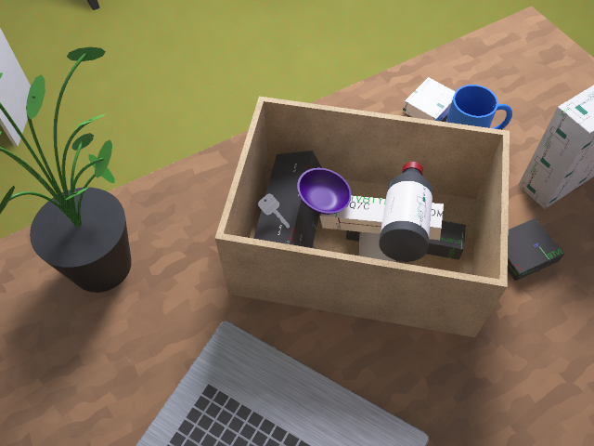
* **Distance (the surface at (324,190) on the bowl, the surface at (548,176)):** 36.8 cm
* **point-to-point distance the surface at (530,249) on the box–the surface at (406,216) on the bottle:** 28.1 cm
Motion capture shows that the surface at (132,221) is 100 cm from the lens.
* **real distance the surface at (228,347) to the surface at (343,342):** 16.6 cm
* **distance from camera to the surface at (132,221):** 100 cm
